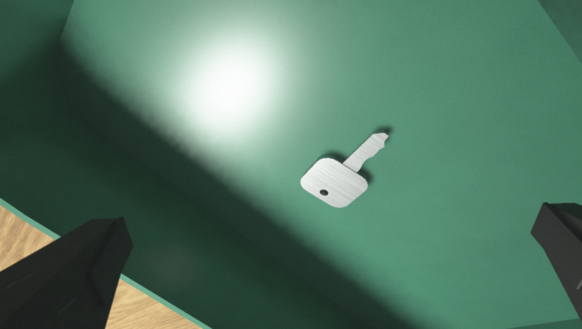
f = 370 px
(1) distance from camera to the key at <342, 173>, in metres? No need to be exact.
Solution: 0.15 m.
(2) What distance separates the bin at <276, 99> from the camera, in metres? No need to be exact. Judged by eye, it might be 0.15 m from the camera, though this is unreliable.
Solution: 0.14 m.
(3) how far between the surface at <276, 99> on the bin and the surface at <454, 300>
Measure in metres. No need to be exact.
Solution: 0.14 m.
